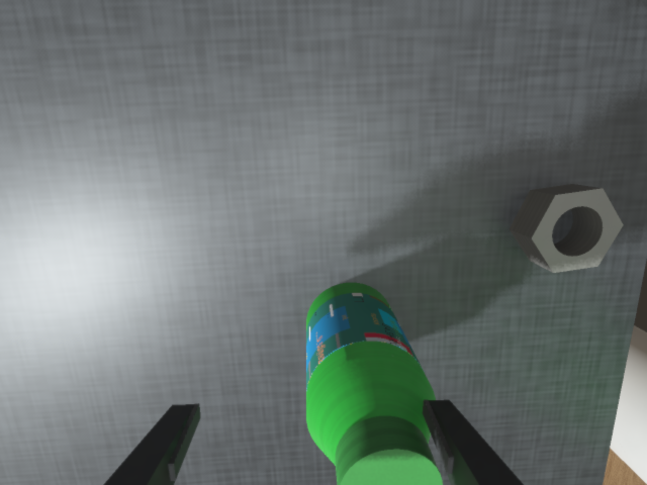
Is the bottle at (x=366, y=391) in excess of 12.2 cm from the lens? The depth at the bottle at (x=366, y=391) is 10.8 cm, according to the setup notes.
nope

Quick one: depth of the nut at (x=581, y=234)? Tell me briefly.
The depth is 16.8 cm.

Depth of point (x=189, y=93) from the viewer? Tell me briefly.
The depth is 15.3 cm.

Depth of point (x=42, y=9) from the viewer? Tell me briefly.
It's 14.3 cm away.

